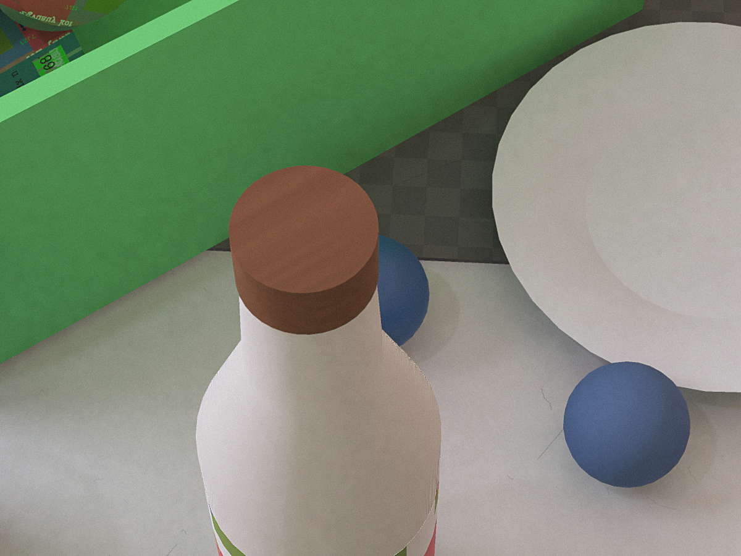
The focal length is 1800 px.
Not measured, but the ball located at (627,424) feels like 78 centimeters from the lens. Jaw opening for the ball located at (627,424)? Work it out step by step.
Distance from the camera ≈ 56.2 cm
Edge pixels: (566, 406), (686, 442)
Apparent size = √((686 − 566)² + (442 − 406)²) = 125 px
Actual size = distance from the camera × apparent size / focal length = 56.2 × 125 / 1800 = 3.9 cm
